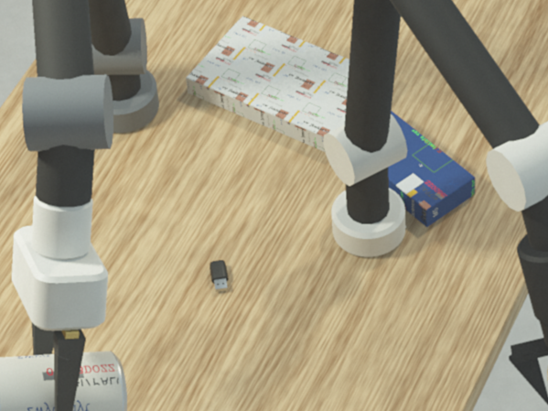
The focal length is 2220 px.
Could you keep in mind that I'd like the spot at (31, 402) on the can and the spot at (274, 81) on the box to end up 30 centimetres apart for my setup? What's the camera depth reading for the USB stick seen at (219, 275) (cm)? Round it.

approx. 218 centimetres

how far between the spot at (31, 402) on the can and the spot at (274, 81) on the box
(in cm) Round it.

approx. 65 centimetres

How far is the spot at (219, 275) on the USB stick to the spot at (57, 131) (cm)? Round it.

approx. 51 centimetres

